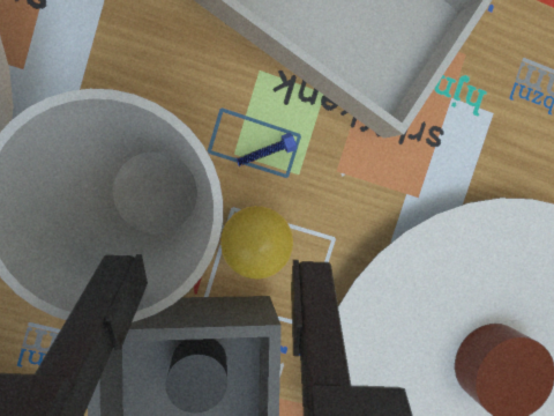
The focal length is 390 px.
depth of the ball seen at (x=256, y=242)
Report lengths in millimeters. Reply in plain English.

I'd estimate 193 mm.

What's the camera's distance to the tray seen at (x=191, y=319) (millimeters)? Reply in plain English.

Looks like 196 mm.

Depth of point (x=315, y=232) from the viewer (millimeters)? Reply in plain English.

238 mm or so.

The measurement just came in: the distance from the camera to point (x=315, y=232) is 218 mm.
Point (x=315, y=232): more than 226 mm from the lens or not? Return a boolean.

false

